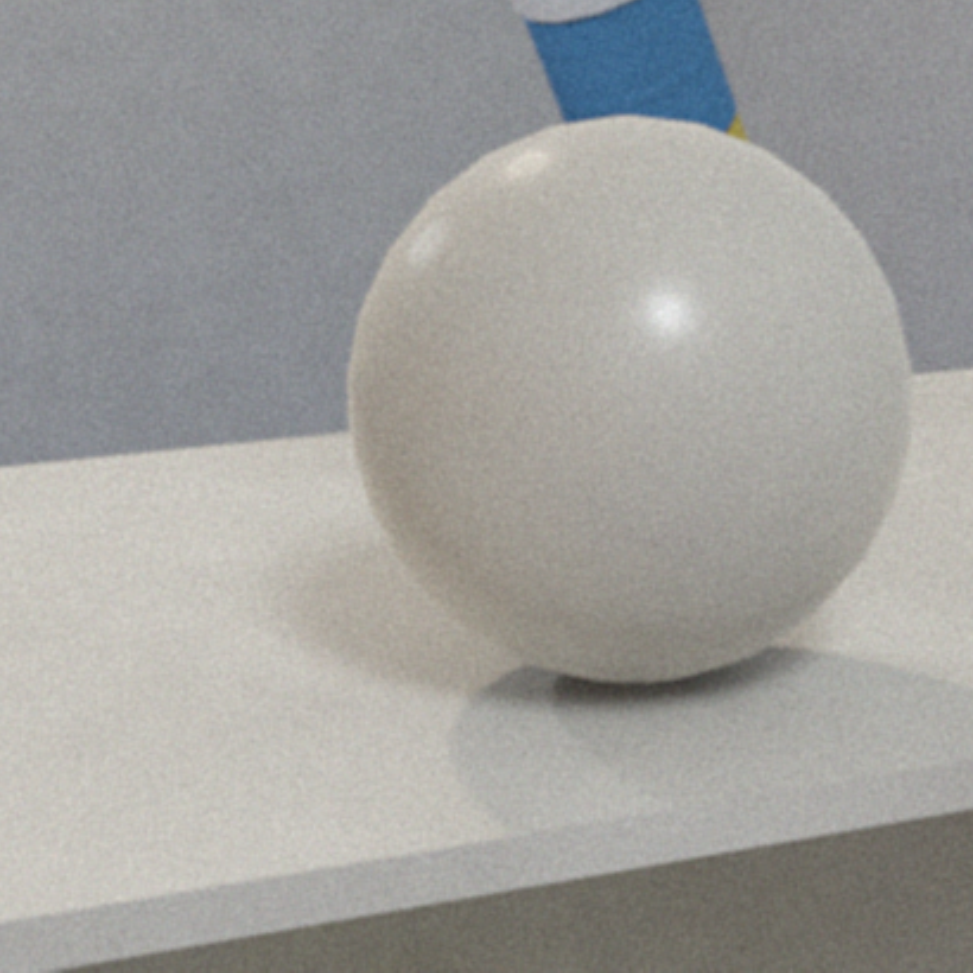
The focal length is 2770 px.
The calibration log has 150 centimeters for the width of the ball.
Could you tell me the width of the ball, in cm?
I think there's been a mix-up: it looks like 6.4 centimeters, not 150 centimeters.

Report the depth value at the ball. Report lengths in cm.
29.6 centimeters

